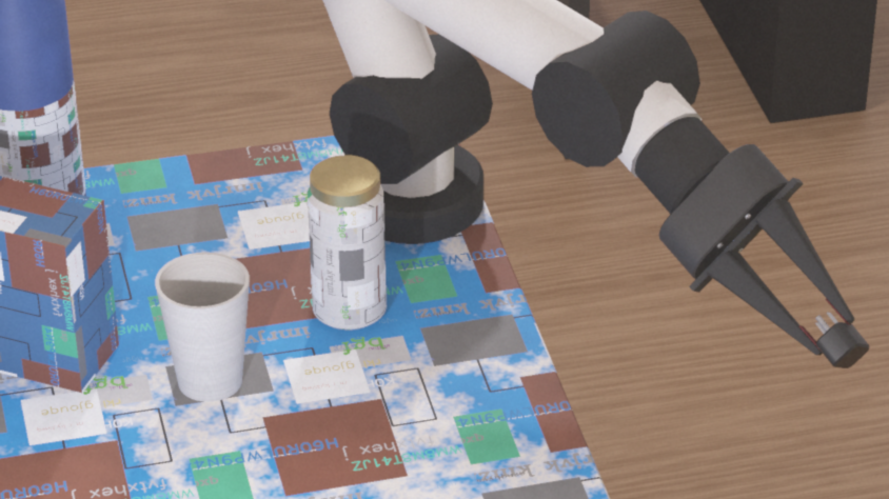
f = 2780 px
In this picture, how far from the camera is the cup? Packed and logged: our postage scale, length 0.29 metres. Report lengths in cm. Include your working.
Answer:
Real span ≈ 12.2 cm
Endpoints: (195, 252), (228, 396)
Span in pixels = √((228 - 195)² + (396 - 252)²) = 148 px
Depth = focal length × real span / span in pixels = 2780 × 12.2 / 148 = 229.2 cm
